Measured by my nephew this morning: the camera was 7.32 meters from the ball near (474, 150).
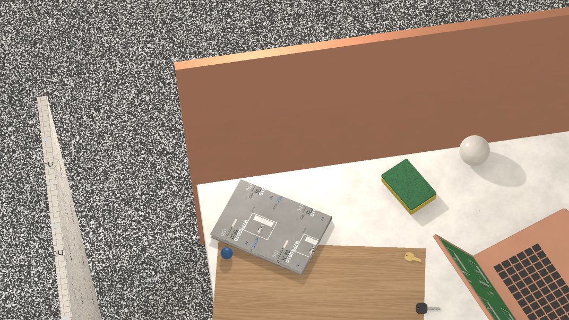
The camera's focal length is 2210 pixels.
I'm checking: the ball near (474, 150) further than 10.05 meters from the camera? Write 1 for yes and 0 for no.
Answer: 0
